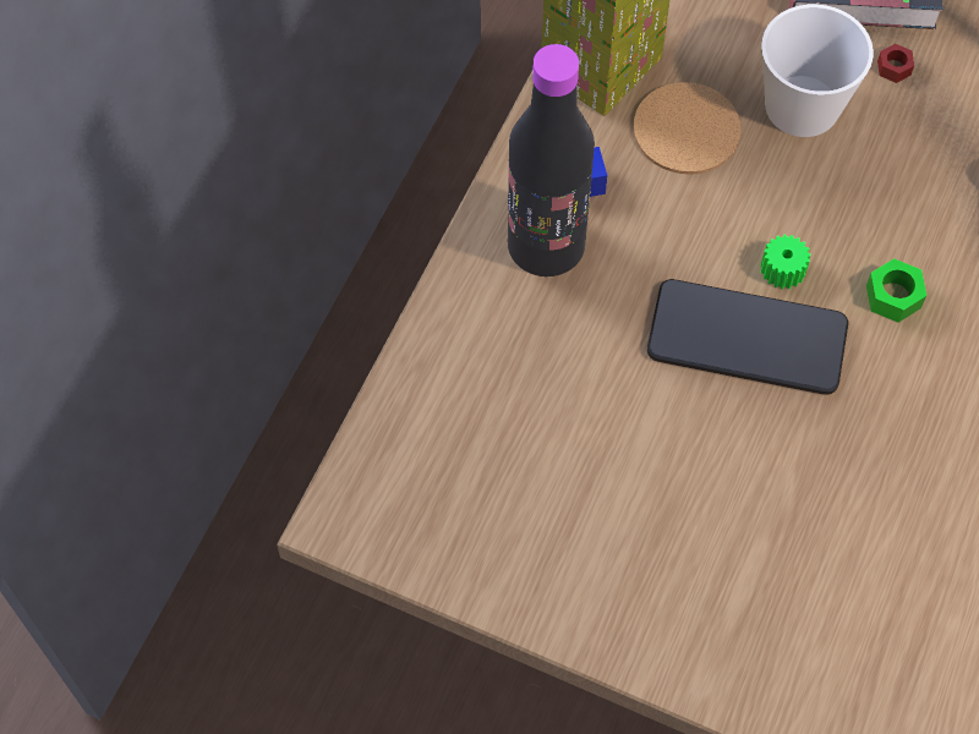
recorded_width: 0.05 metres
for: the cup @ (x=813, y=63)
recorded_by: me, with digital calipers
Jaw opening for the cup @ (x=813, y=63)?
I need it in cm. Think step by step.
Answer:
Physical size = 5.0 cm (from the question)
No estimate is needed, so the answer is 5.0 cm.
